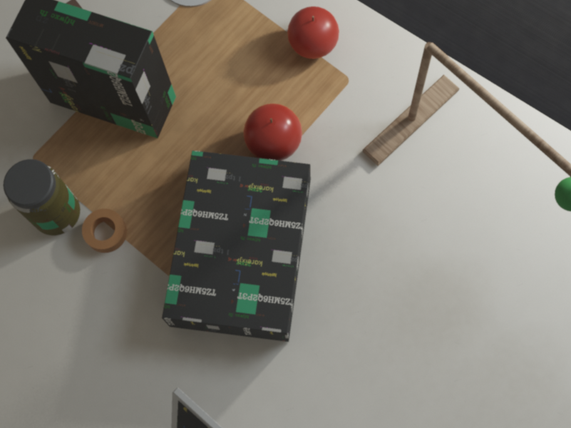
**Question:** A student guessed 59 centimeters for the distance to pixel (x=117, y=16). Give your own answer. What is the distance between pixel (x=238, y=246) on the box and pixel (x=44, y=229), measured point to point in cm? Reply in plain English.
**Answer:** 25.9 centimeters

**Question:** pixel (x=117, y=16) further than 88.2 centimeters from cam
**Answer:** Yes.

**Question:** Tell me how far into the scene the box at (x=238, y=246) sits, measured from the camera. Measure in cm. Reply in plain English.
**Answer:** It's roughly 111.3 centimeters from the lens.

